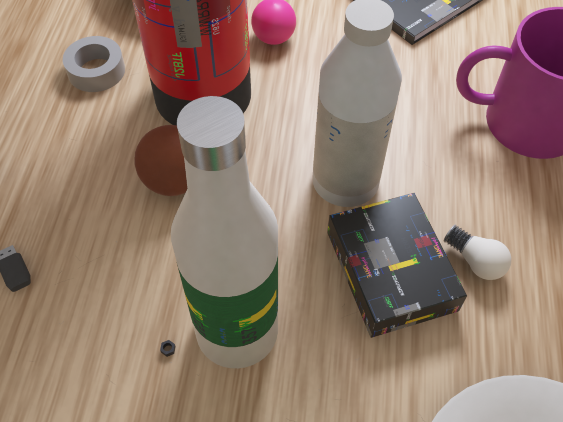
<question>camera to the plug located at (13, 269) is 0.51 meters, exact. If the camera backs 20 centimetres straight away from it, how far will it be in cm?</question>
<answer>71 centimetres</answer>
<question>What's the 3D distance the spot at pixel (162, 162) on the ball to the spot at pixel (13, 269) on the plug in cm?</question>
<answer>about 13.7 centimetres</answer>
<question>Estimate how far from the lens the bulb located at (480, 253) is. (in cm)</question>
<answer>about 49.8 centimetres</answer>
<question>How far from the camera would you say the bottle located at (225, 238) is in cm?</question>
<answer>about 34.6 centimetres</answer>
